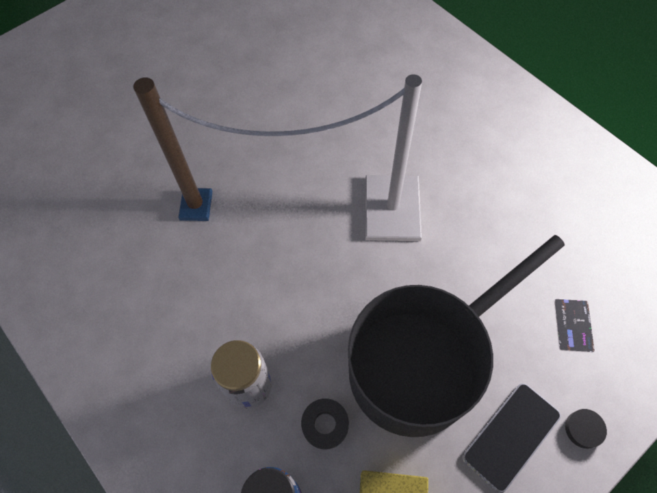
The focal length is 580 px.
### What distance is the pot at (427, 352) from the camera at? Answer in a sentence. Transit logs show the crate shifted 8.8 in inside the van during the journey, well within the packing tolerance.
The z-distance from the camera to the pot at (427, 352) is 36 in.

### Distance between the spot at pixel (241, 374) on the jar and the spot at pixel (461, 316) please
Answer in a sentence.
Measured in 3D, the distance from the spot at pixel (241, 374) on the jar to the spot at pixel (461, 316) is 13.1 in.

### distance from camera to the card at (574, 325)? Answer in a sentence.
The z-distance from the camera to the card at (574, 325) is 36.7 in.

